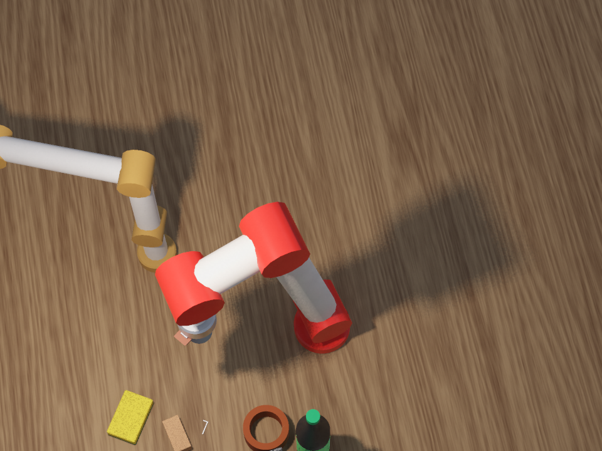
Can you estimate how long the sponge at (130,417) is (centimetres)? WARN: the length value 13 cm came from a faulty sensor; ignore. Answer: approx. 11 cm
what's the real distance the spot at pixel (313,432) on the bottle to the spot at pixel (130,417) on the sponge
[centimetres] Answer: approx. 48 cm
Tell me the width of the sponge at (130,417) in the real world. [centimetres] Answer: approx. 7 cm
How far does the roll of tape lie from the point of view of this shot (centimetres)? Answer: approx. 306 cm
